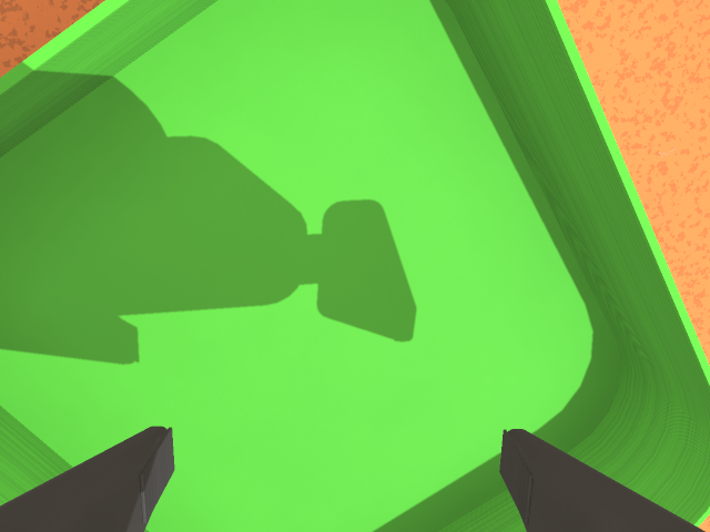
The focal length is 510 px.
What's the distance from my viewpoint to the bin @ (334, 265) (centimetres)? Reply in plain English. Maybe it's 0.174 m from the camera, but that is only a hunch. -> Measured from the camera, the bin @ (334, 265) is 18 centimeters away.
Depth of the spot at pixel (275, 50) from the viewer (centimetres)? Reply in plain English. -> The spot at pixel (275, 50) sits 15.4 centimeters from the camera.
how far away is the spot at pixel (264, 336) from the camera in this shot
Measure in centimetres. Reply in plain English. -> The range from the camera to the spot at pixel (264, 336) is 18.6 centimeters.
